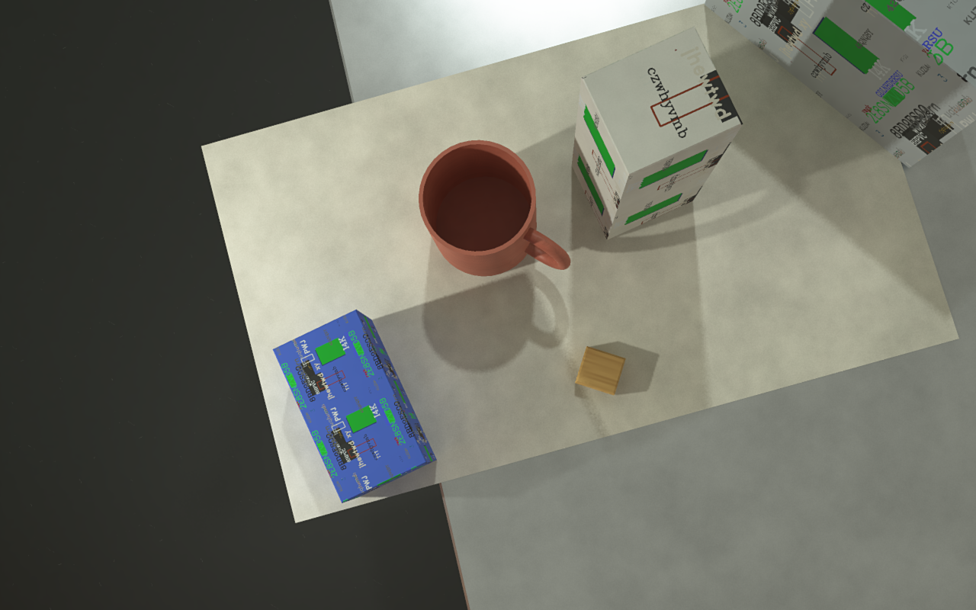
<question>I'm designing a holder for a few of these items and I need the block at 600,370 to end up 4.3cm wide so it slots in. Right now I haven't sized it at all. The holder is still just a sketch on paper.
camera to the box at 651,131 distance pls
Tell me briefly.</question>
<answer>Estimated at 66.6cm.</answer>
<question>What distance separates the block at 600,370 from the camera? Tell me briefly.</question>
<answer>86cm or so.</answer>
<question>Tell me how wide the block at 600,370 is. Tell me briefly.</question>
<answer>3.1cm</answer>
